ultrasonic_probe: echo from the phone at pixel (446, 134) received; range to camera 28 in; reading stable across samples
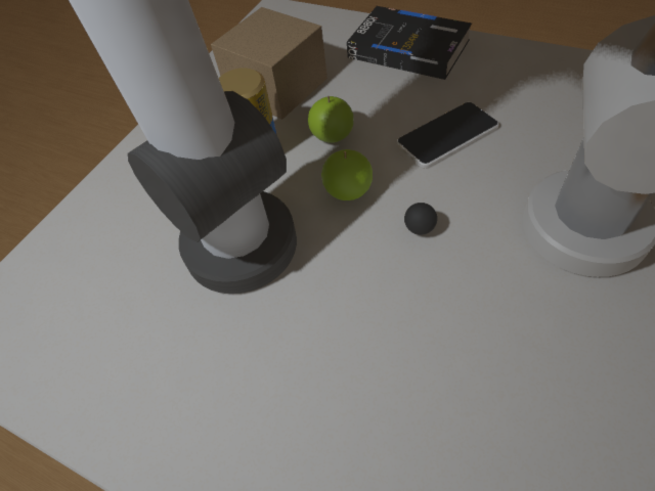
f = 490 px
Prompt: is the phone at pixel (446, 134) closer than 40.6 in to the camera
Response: yes

